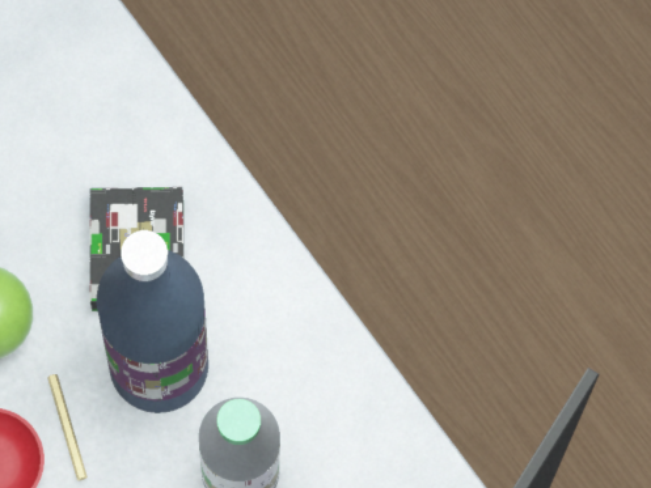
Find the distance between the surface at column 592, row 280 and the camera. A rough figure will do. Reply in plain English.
I'd estimate 3.2 m.
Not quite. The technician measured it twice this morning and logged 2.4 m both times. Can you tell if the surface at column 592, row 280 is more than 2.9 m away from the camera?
no
